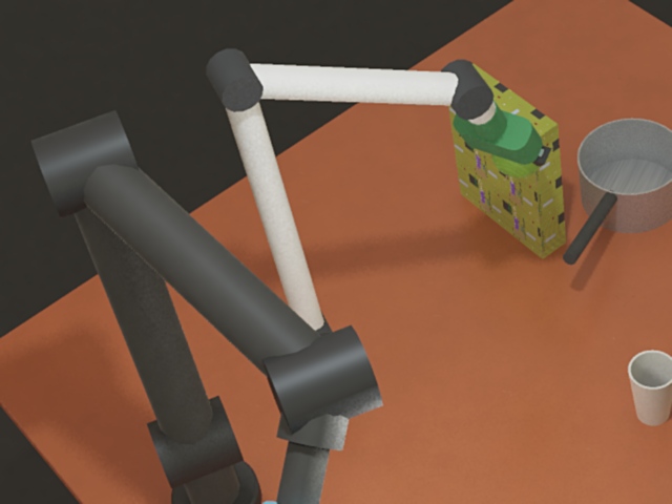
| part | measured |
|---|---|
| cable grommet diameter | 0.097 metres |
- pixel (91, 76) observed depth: 4.35 metres
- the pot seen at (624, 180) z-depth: 2.68 metres
